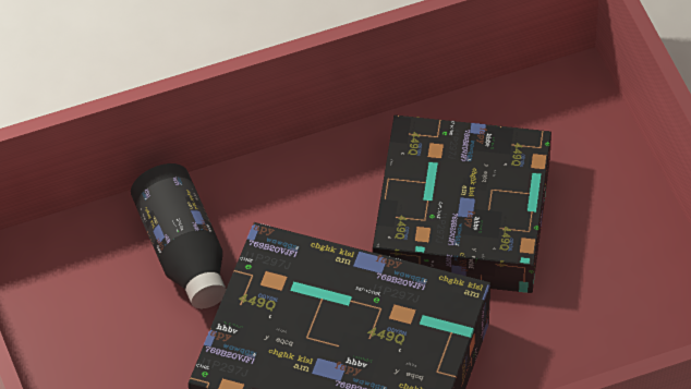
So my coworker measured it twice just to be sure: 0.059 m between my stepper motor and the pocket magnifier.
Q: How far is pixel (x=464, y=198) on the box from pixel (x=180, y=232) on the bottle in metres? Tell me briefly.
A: Approximately 0.23 m.
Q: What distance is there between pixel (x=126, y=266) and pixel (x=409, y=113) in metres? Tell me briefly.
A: Close to 0.28 m.
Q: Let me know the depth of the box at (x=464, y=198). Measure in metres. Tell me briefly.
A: 3.27 m, roughly.
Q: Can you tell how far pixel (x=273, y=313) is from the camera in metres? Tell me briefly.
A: 3.19 m or so.
